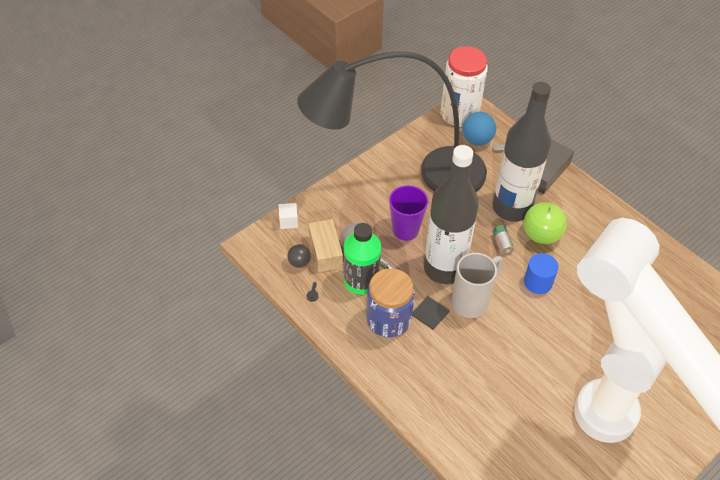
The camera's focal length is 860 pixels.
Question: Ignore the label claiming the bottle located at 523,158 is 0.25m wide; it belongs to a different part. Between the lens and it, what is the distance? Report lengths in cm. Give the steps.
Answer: Real size ≈ 7.4 cm
Edge pixels: (505, 146), (547, 156)
Size in the image = sqrt((547 - 505)^2 + (156 - 146)^2) = 43 px
Distance from the camera = focal length * real size / size in the image = 860 * 7.4 / 43 = 148.0 cm
